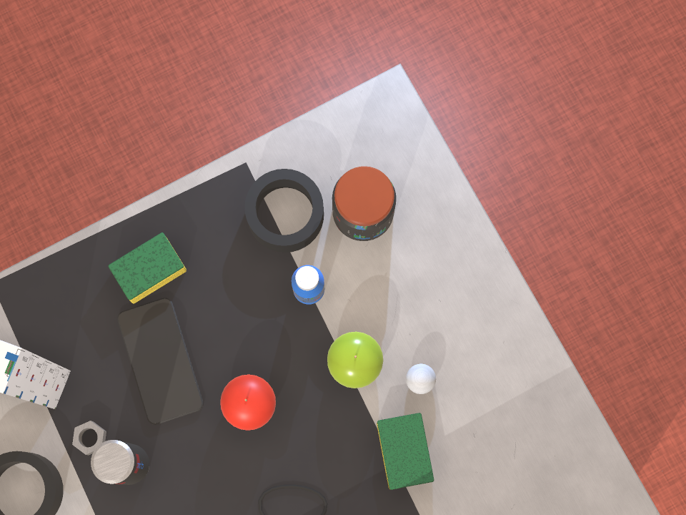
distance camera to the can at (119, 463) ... 156 cm
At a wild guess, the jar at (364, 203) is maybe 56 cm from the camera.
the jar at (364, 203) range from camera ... 166 cm
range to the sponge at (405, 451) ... 166 cm
